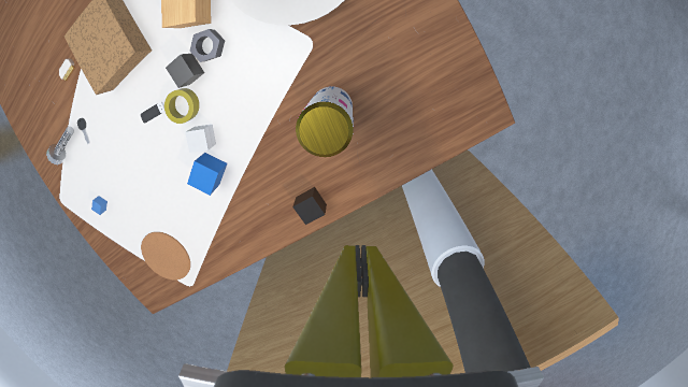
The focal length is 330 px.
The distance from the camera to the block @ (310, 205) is 440 millimetres.
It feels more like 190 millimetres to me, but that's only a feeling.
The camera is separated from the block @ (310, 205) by 440 millimetres.
